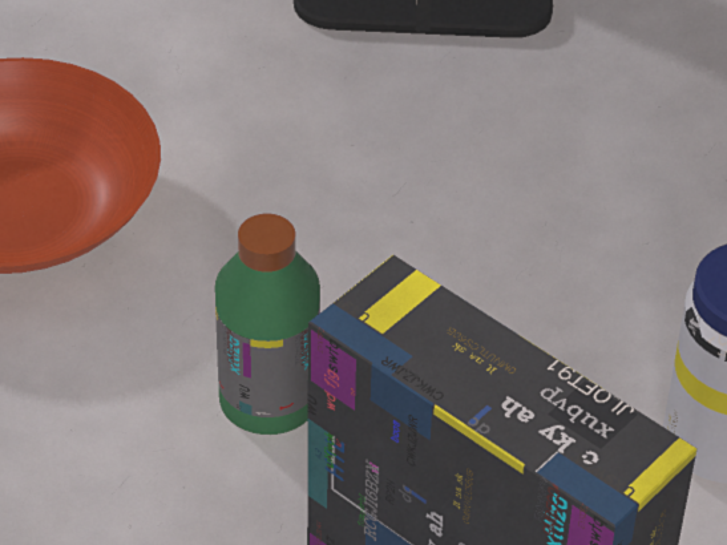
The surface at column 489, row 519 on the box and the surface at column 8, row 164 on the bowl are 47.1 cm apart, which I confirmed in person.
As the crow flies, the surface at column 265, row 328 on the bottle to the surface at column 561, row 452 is 24.6 cm.
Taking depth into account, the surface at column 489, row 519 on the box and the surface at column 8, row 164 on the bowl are 47.1 cm apart.
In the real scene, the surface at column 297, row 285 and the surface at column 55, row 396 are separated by 16 cm, point to point.
